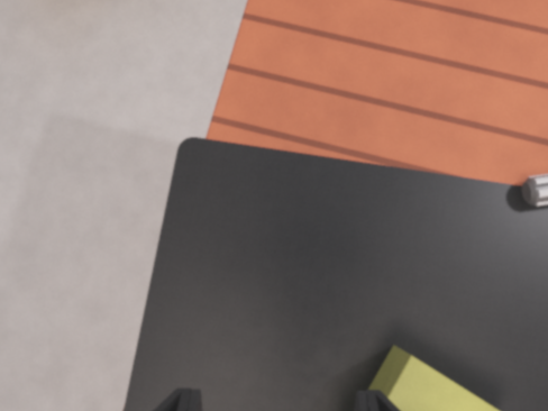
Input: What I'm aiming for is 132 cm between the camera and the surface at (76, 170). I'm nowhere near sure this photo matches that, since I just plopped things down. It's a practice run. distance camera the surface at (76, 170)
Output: 130 cm
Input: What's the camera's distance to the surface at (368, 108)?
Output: 46 cm
